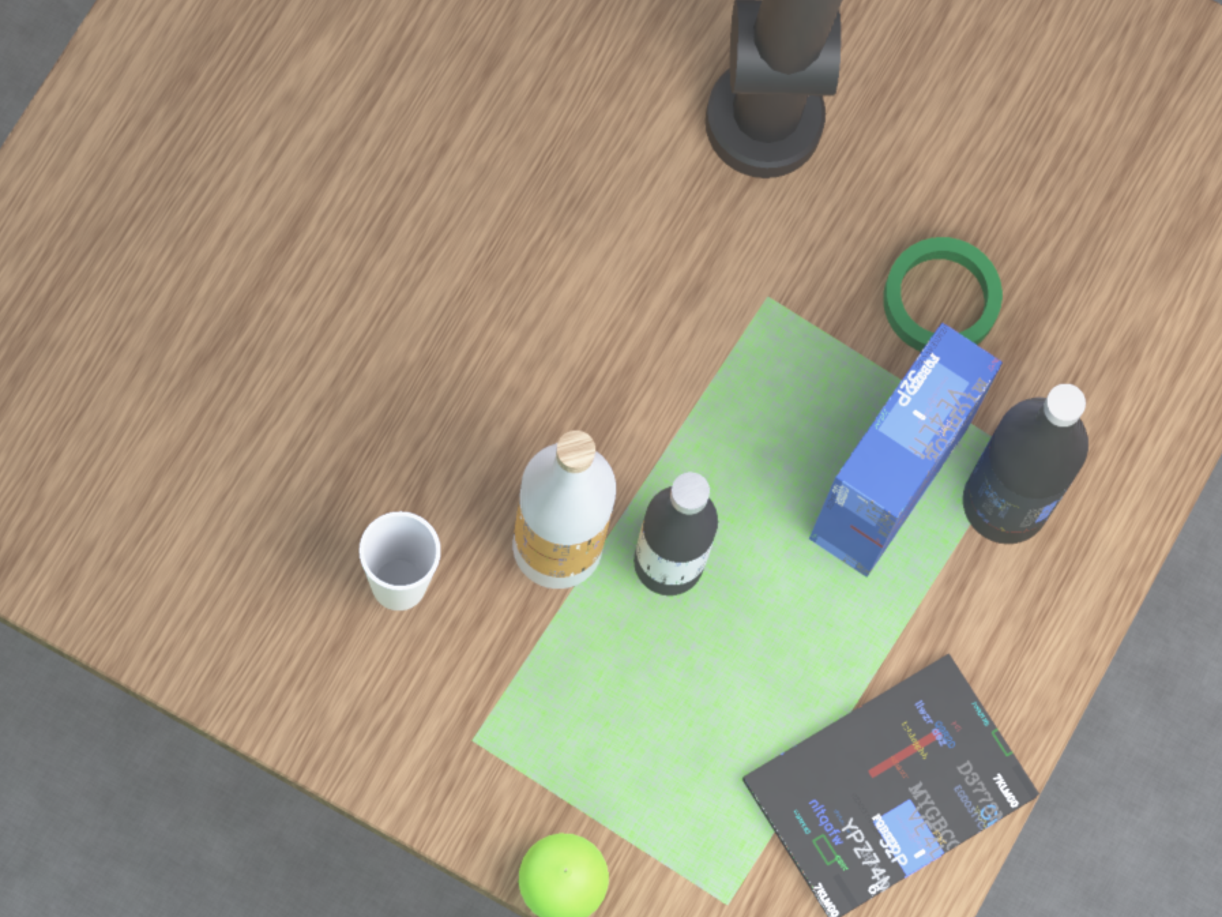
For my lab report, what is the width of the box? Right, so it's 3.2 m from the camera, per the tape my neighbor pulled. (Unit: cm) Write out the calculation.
Depth ~ 320.0 cm (given)
Opposite edges: (871, 427), (937, 472)
Size in pixels = sqrt((937 - 871)**2 + (472 - 427)**2) = 80 px
Focal length ~ 3980 px
Actual size = depth * size in pixels / focal length = 320.0 * 80 / 3980 = 6.4 cm
